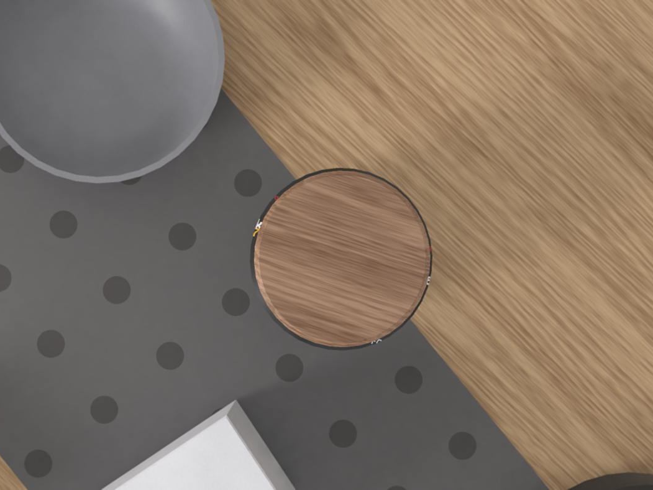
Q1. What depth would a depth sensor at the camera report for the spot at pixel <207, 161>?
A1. About 492 mm.

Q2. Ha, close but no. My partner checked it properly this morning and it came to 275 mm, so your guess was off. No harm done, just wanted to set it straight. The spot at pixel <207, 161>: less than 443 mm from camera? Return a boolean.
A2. True

